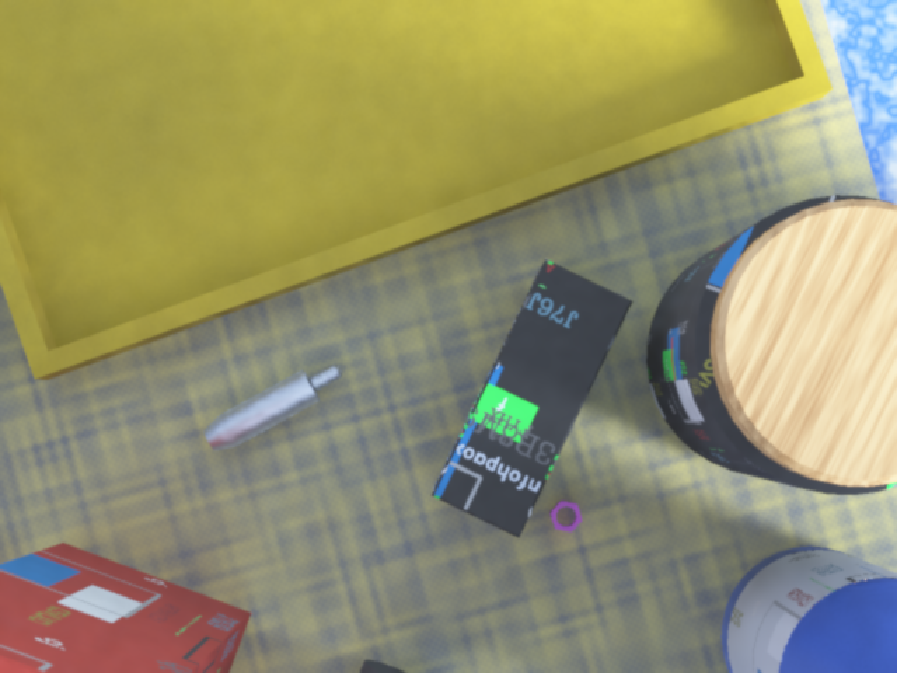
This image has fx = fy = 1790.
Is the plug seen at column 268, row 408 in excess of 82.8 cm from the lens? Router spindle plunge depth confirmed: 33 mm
no
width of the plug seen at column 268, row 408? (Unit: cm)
about 1.2 cm
